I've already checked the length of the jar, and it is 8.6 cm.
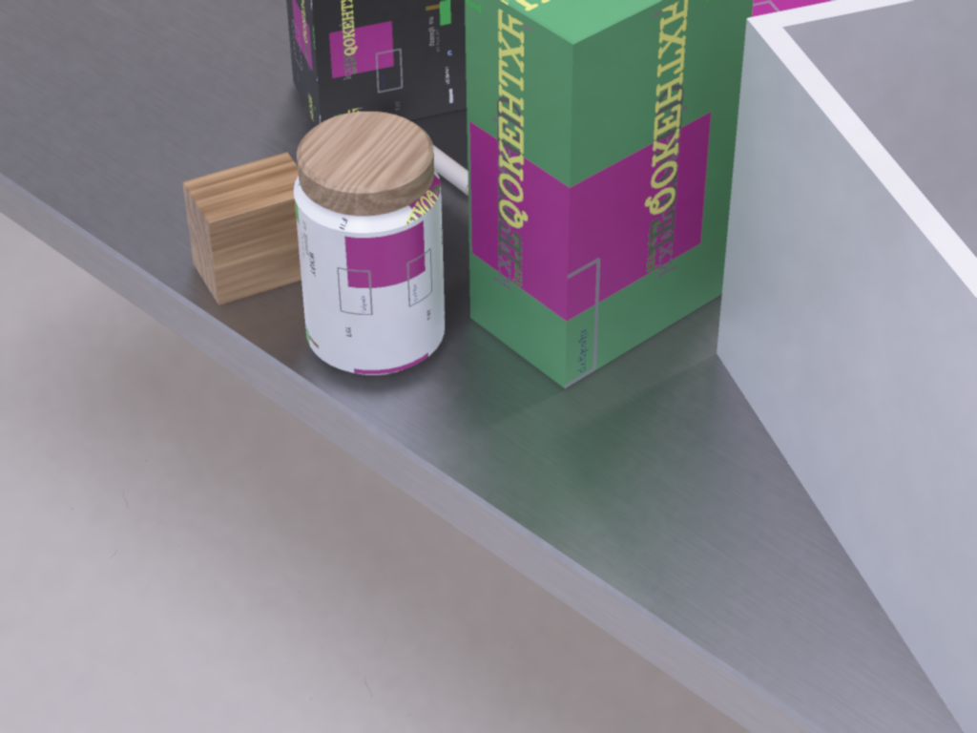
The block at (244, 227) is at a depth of 68.6 cm.
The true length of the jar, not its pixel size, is 8.6 cm.
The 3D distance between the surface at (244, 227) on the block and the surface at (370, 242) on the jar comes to 7.1 cm.
